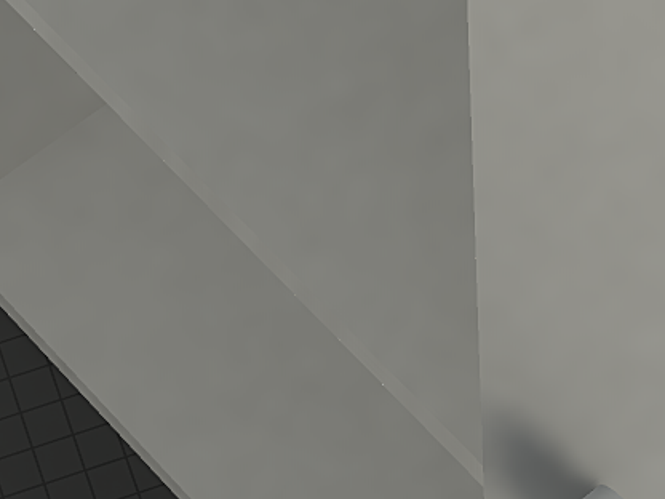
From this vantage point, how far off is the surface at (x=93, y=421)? approx. 75.4 cm
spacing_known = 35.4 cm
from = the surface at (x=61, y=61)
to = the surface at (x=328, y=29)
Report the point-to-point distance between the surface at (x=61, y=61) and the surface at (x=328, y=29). 35.4 cm
